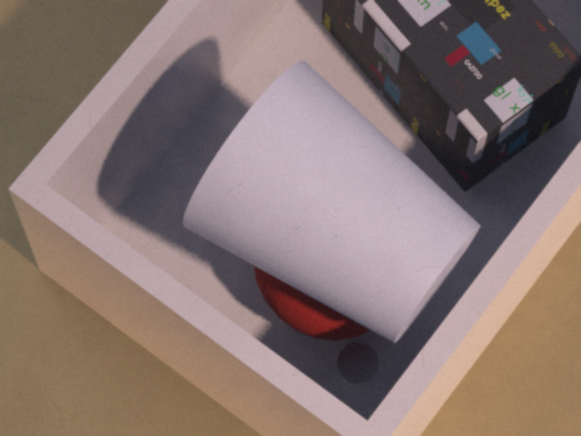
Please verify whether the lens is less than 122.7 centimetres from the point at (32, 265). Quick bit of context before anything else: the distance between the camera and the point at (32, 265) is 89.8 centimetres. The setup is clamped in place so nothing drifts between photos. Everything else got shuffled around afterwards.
yes
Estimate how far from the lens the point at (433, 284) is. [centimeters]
about 76.6 centimetres
